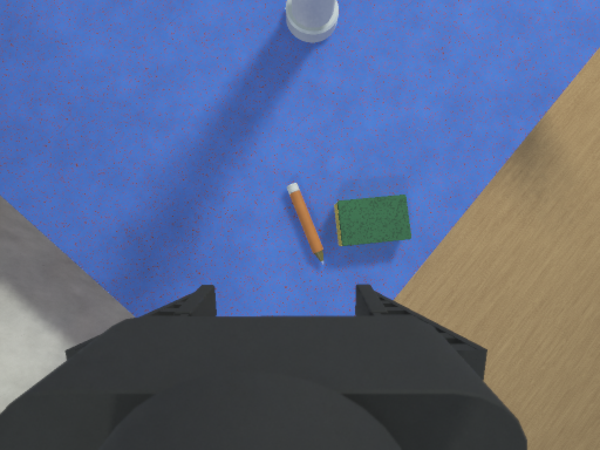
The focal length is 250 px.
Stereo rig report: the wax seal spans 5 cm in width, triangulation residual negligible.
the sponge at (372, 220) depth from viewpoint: 39 cm
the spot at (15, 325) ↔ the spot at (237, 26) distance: 70 cm
